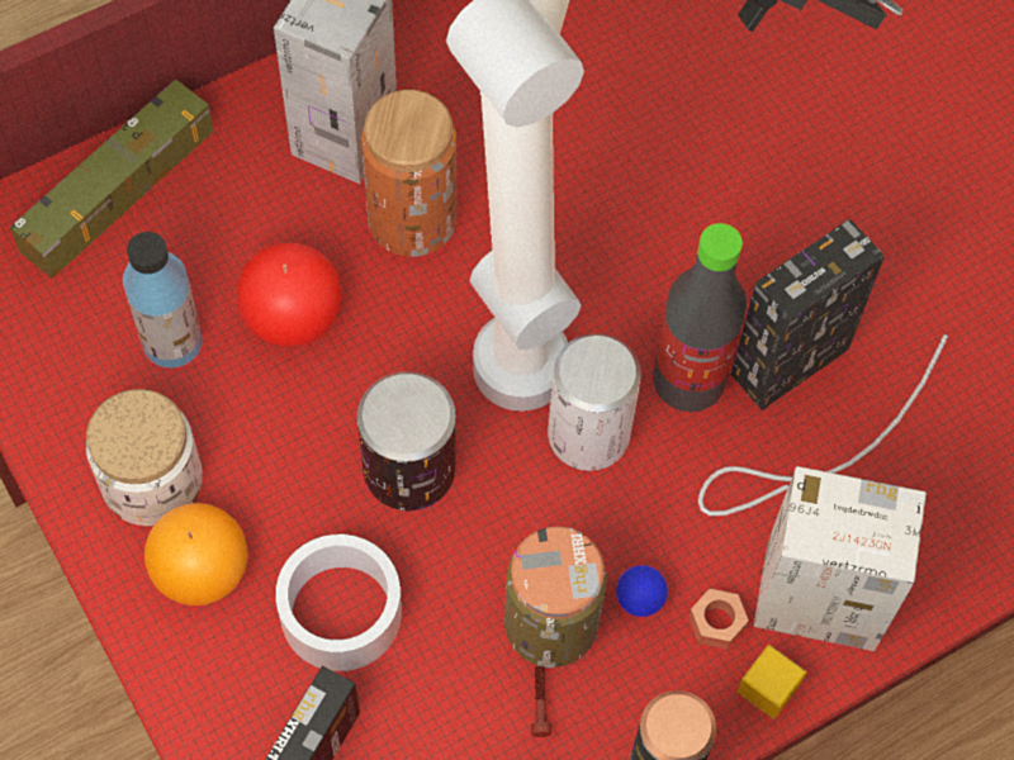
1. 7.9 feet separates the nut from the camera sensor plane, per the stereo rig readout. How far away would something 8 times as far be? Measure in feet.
Going by the figure you gave, it's 63.2 feet.
